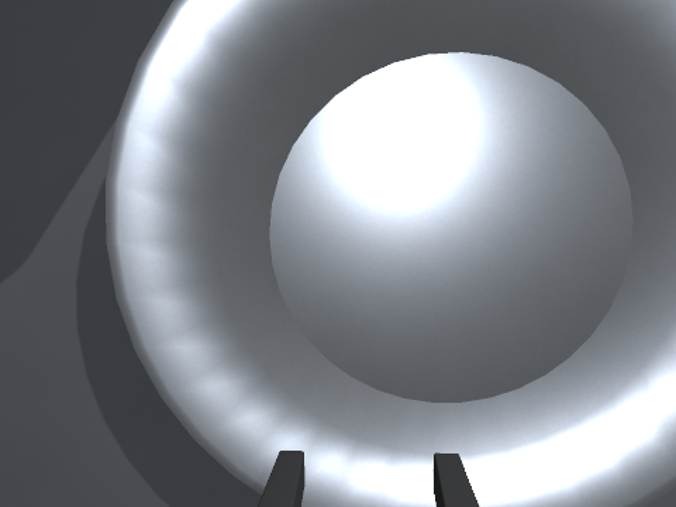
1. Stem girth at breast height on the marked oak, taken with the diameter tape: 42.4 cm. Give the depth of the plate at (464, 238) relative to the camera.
about 13 cm
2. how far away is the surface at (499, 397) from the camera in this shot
about 14 cm
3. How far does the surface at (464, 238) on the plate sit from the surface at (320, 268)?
about 3.7 cm
